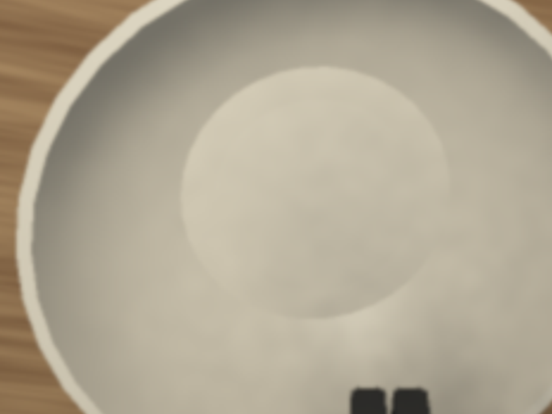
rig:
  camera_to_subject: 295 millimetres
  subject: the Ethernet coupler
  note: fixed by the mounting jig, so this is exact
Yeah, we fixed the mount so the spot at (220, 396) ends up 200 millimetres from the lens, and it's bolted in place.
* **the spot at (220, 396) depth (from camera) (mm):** 200
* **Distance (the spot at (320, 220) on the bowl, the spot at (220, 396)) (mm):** 51
